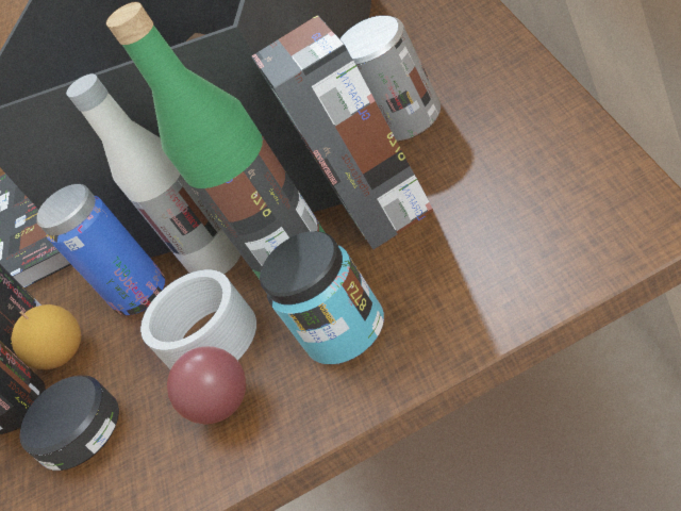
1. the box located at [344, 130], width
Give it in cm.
6.9 centimeters.
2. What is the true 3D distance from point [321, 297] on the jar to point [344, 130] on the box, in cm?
15.3 centimeters.
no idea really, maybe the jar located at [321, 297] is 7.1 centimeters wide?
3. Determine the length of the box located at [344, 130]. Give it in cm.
20.8 centimeters.
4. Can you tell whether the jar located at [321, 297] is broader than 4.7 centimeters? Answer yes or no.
Yes.
